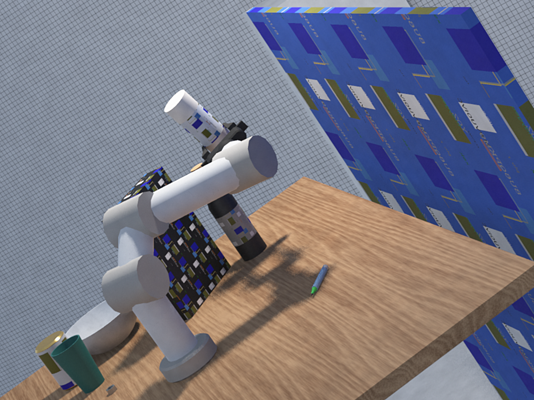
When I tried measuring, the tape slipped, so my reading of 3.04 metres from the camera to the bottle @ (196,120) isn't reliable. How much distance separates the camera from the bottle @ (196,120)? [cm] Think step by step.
Actual size ≈ 13.5 cm
Opposite edges: (171, 98), (220, 141)
Size in pixels = √((220 − 171)² + (141 − 98)²) = 65 px
Focal length ≈ 1610 px
Distance from the camera = focal length × actual size ÷ size in pixels = 1610 × 13.5 ÷ 65 = 334.4 cm
